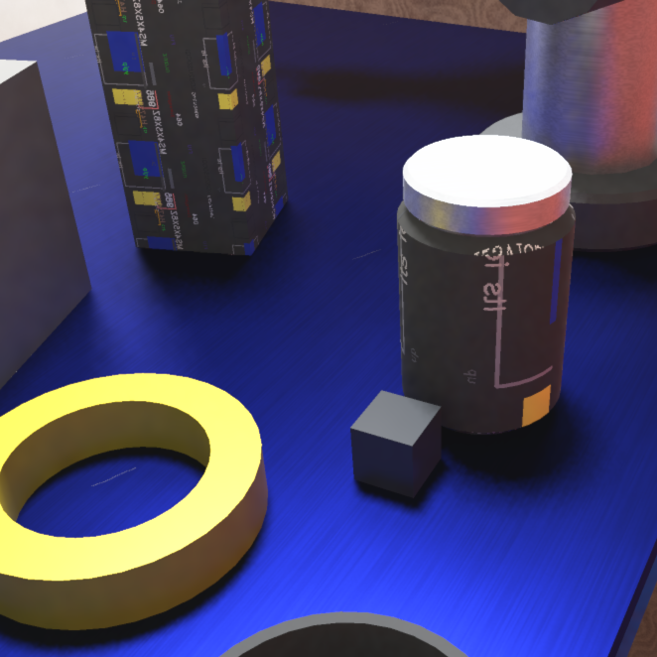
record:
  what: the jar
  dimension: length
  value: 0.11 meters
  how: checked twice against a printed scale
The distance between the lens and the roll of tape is 0.284 meters.
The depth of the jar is 0.32 meters.
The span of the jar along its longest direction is 0.11 meters.
